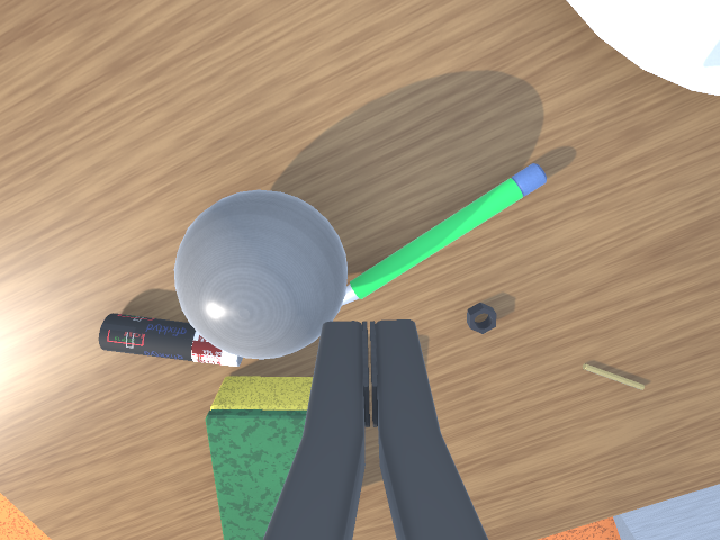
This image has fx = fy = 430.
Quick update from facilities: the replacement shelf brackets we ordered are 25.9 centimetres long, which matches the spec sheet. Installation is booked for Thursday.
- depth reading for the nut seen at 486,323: 21.5 centimetres
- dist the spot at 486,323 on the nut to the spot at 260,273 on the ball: 12.5 centimetres
